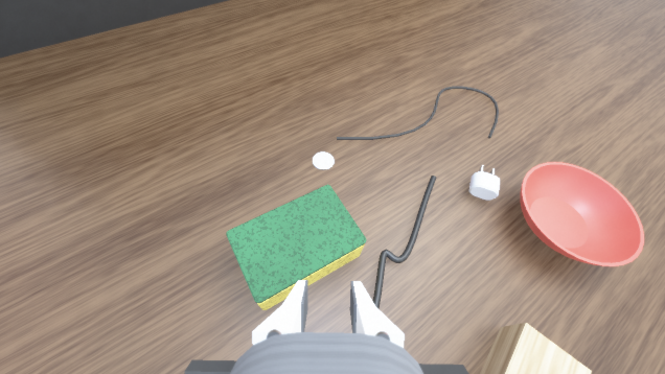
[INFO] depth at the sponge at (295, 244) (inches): 9.4
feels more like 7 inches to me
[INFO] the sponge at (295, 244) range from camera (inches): 9.4
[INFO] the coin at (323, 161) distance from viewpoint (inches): 13.2
